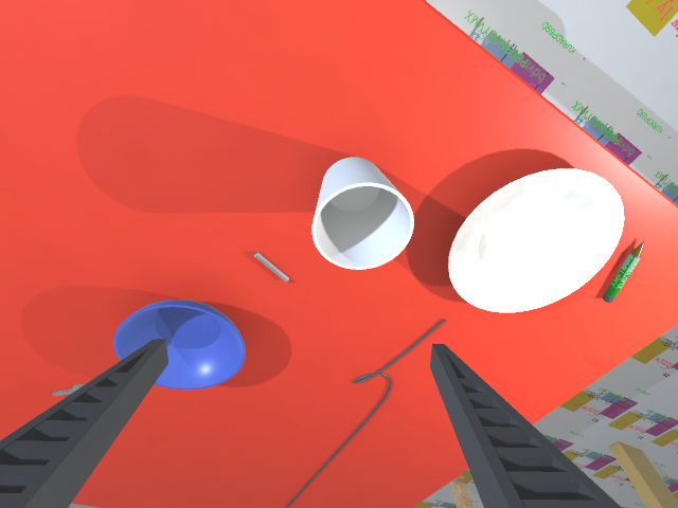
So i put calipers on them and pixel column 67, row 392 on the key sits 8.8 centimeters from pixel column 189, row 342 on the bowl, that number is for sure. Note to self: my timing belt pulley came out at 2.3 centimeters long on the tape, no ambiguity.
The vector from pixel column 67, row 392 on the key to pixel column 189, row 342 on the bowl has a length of 8.8 centimeters.
